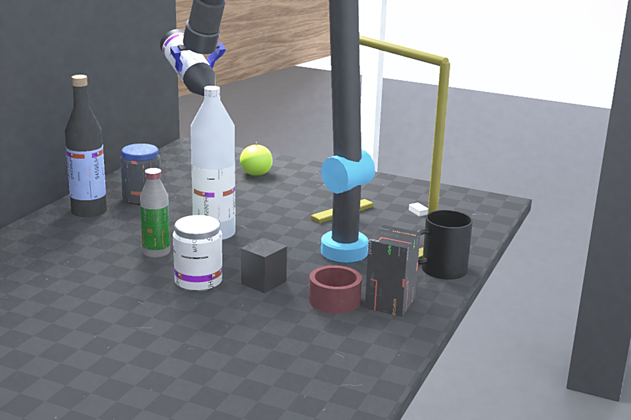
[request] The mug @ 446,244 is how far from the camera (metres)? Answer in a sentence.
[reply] Measured from the camera, the mug @ 446,244 is 1.71 m away.
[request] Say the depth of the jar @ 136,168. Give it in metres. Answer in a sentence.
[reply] The jar @ 136,168 has a depth from the camera of 1.99 m.
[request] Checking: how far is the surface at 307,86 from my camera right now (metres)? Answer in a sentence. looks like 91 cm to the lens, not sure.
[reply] The distance from the camera to the surface at 307,86 is 6.22 m.
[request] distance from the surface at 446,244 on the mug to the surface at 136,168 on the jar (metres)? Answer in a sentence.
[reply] The 3D distance between the surface at 446,244 on the mug and the surface at 136,168 on the jar comes to 0.72 m.
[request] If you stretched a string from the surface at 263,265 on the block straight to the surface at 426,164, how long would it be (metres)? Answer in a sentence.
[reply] The vector from the surface at 263,265 on the block to the surface at 426,164 has a length of 3.26 m.
